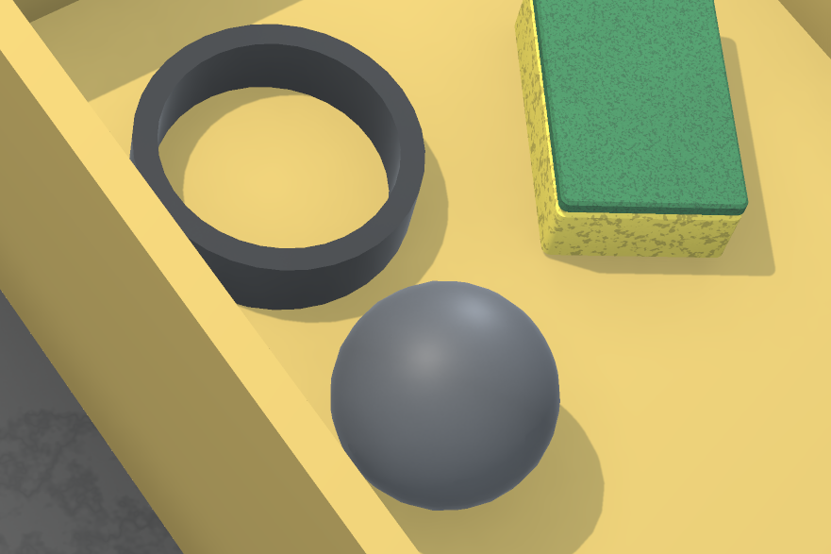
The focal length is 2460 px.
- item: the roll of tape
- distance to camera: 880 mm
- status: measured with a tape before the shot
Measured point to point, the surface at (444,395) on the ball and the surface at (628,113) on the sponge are 157 mm apart.
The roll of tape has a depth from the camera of 880 mm.
